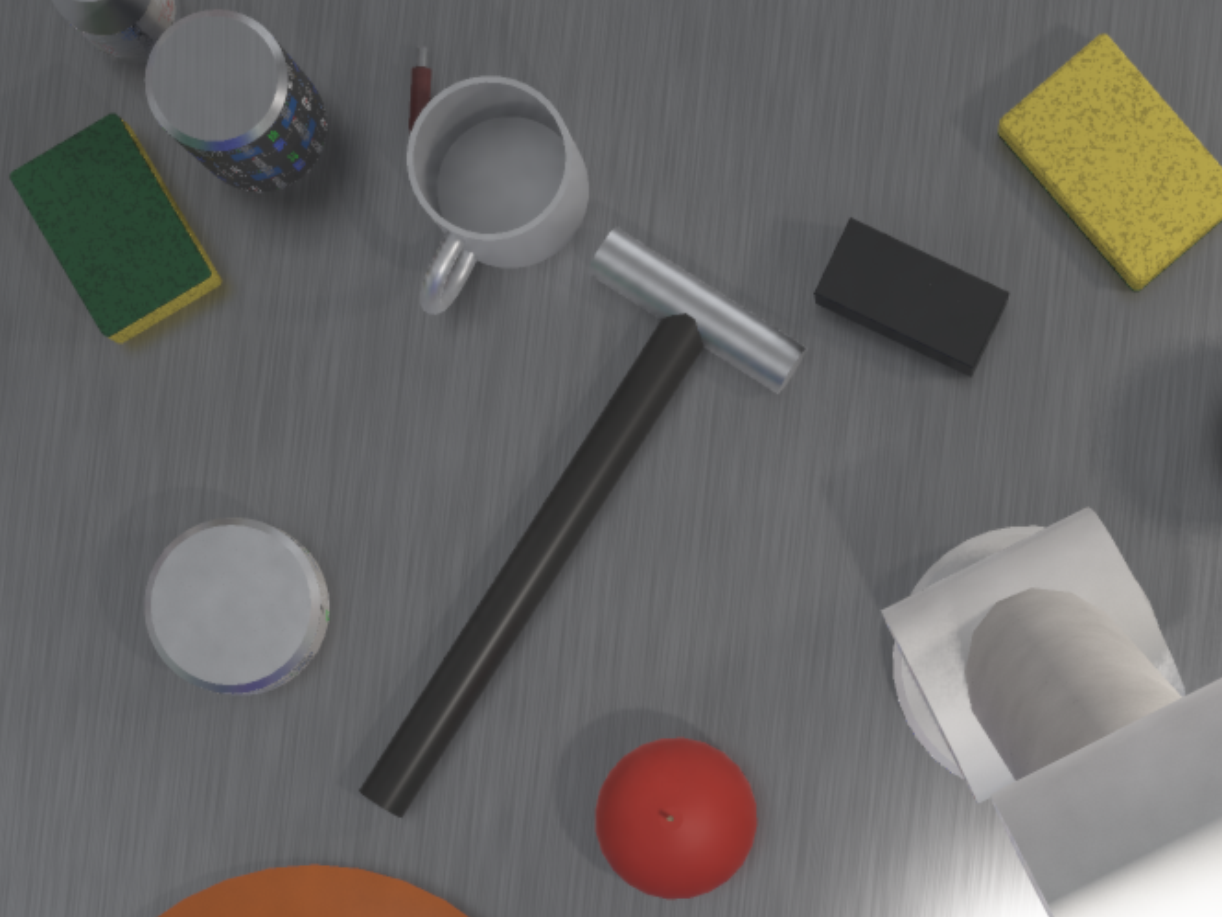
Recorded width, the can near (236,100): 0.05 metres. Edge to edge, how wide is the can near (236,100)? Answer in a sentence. The stated value is 0.05 metres.
